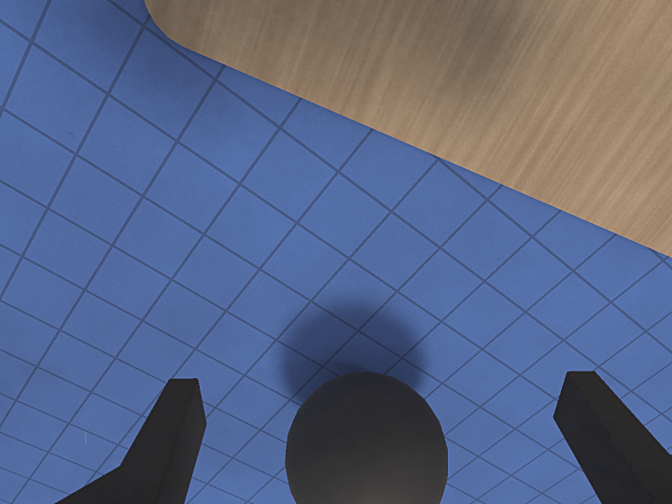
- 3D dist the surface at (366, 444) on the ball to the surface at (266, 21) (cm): 12.3
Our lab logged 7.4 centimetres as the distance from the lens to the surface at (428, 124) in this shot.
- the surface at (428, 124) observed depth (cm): 7.4
